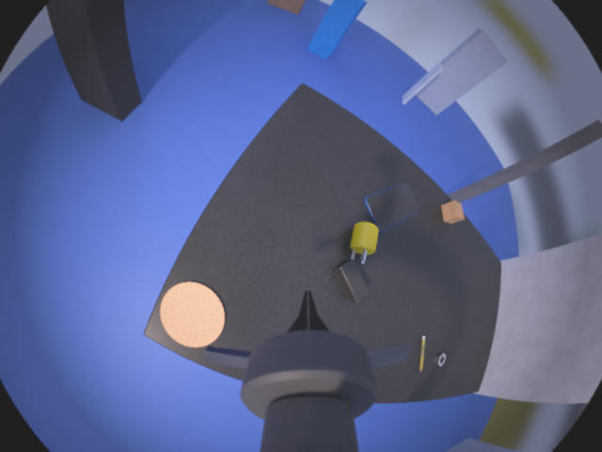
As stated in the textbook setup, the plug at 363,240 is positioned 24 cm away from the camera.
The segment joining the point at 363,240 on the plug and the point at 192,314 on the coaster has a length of 21 cm.
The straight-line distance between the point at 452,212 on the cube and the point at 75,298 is 111 cm.
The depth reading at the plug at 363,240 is 24 cm.
